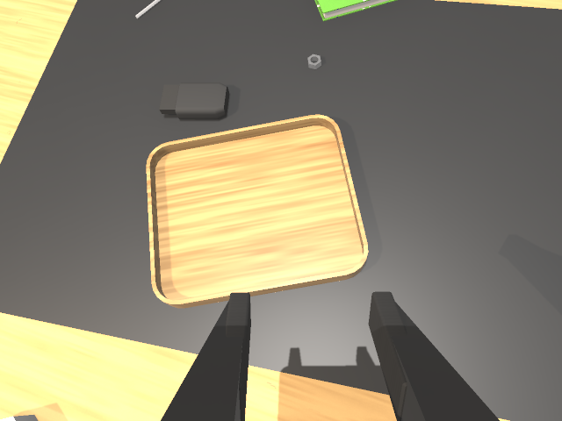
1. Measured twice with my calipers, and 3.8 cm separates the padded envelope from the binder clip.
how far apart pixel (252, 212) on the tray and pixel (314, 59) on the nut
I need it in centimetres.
13.5 cm.
